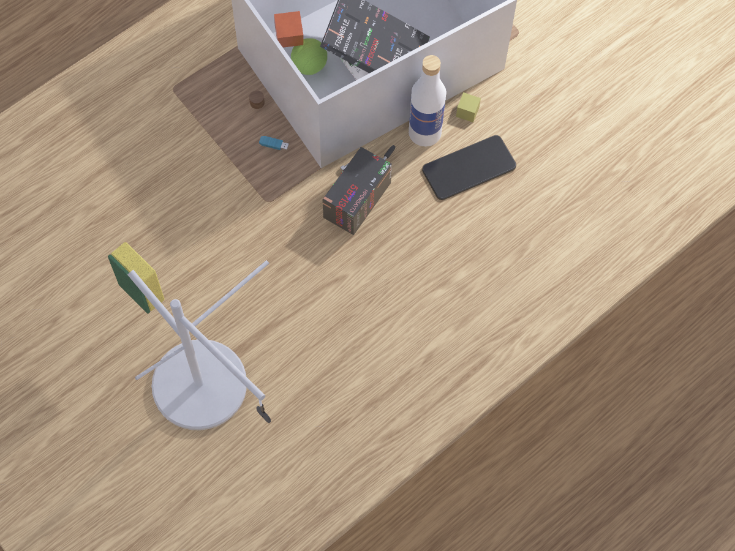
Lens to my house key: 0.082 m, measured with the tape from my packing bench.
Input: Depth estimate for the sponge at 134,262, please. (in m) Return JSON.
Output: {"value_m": 2.14}
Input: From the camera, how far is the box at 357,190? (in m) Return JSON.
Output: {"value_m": 2.38}
